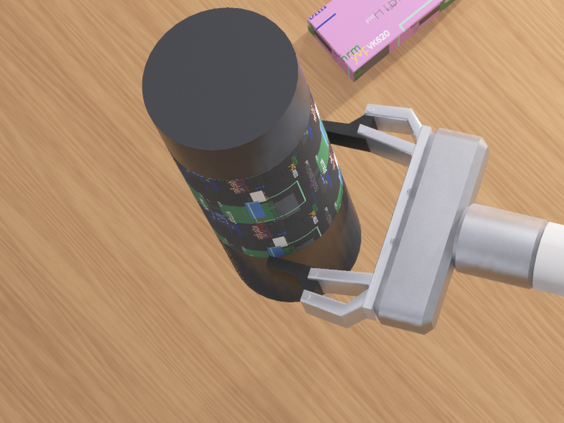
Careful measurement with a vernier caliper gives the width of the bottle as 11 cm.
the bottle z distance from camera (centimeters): 140.8
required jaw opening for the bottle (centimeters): 11
